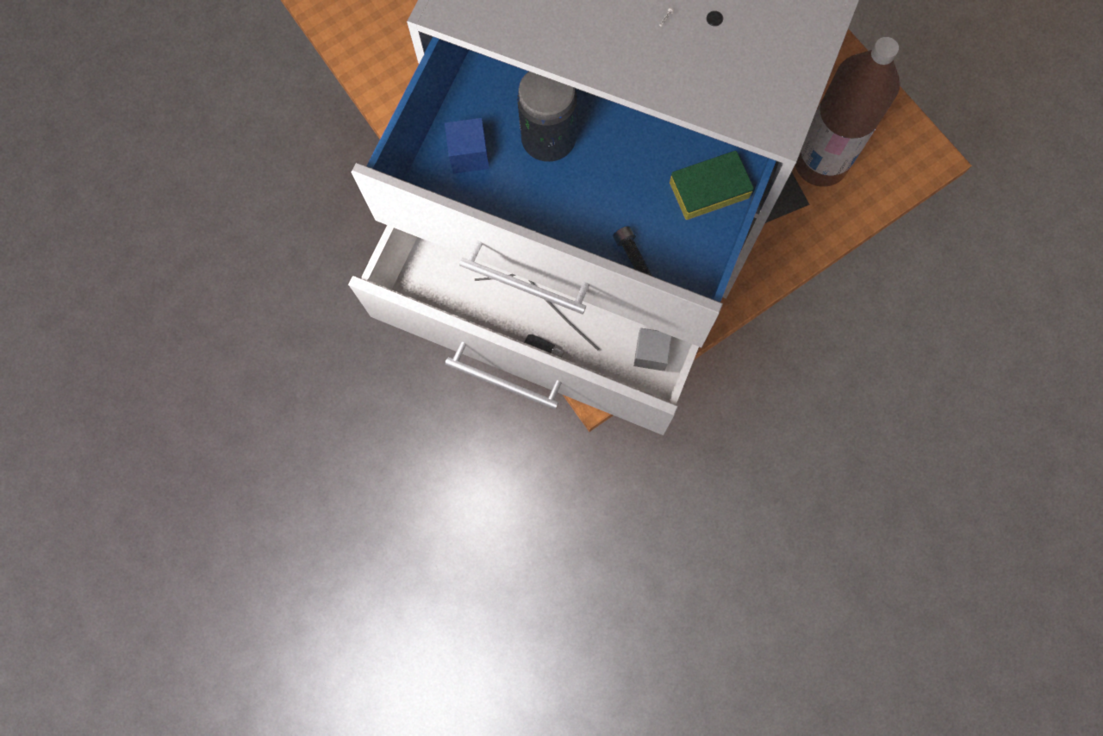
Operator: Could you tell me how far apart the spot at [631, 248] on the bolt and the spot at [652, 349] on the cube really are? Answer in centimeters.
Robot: 15.6 cm
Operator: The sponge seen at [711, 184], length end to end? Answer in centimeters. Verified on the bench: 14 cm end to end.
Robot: 14 cm
